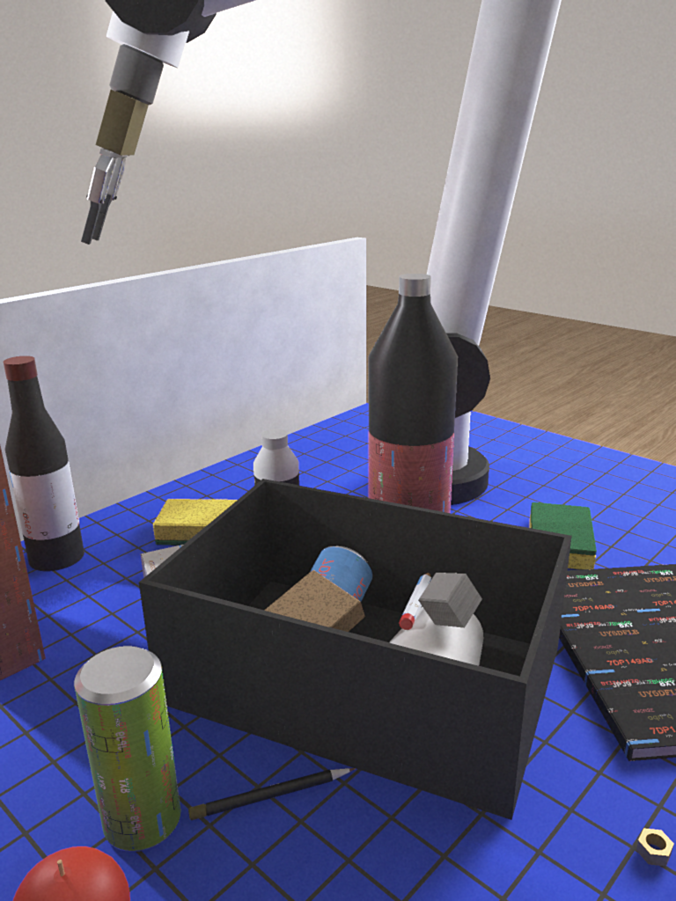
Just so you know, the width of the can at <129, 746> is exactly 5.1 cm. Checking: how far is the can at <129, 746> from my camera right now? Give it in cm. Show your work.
Physical size = 5.1 cm, as given
Opposite edges: (88, 754), (171, 743)
Size in the image = √((171 - 88)² + (754 - 743)²) = 84 px
Focal length ≈ 760 px
Distance = focal length · physical size / size in the image = 760 · 5.1 / 84 = 46.1 cm
